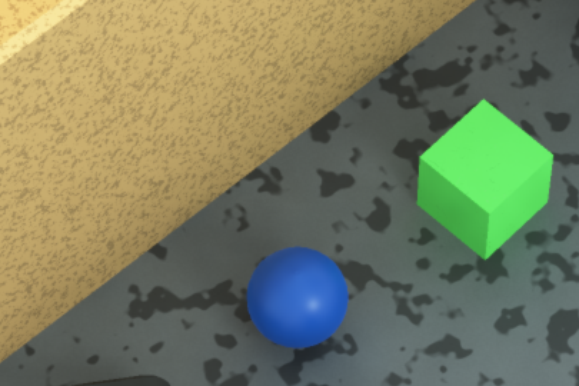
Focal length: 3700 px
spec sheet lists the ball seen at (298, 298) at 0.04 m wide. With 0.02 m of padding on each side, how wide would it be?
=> 0.08 m.
